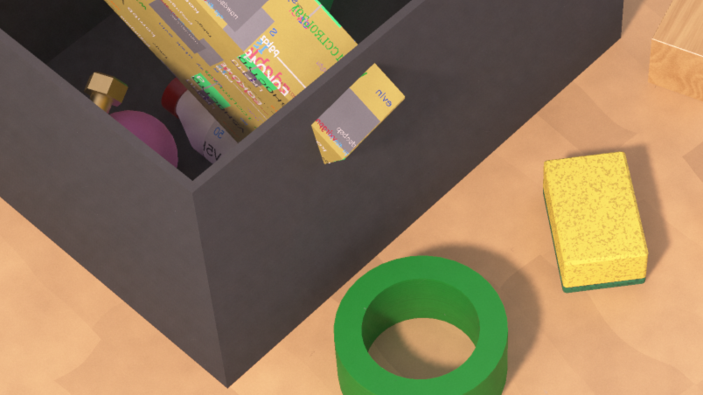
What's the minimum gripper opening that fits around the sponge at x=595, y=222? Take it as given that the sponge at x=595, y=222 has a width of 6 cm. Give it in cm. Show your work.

True size = 6.0 cm (given)
Answer: 6.0 cm
